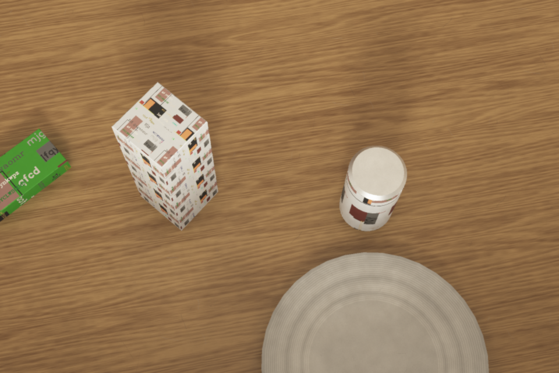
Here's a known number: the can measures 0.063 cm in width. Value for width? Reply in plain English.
That 0.063 cm doesn't fit this picture. I'd estimate 0.063 meters.
